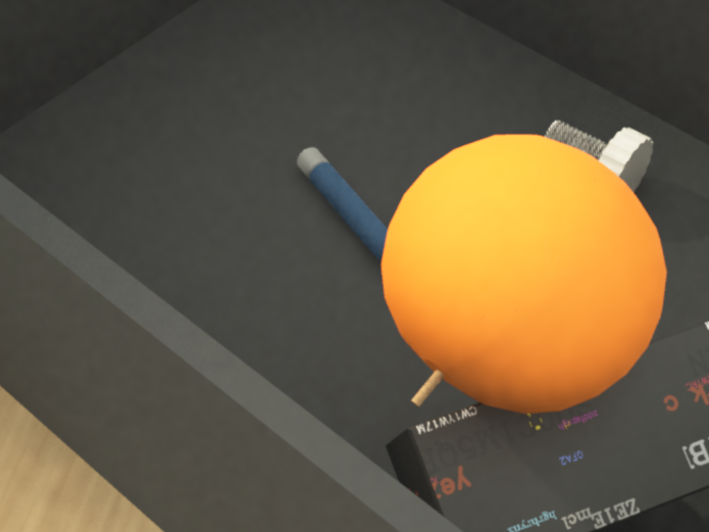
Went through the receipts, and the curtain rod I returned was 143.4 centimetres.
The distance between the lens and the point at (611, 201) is 31.5 centimetres.
